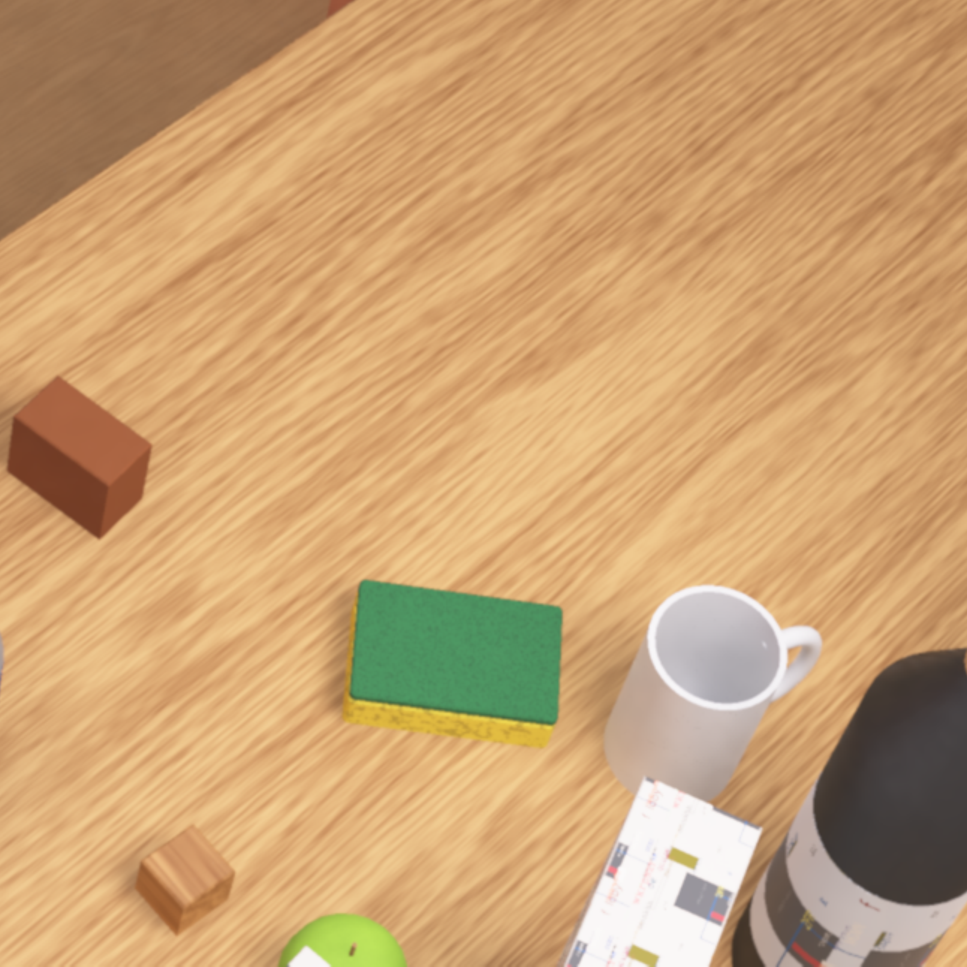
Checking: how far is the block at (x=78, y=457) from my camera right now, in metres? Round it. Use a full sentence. Along the camera's viewing axis, the block at (x=78, y=457) is 1.7 m out.
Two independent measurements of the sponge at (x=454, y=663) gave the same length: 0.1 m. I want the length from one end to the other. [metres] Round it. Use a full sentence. The span of the sponge at (x=454, y=663) along its longest direction is 0.1 m.
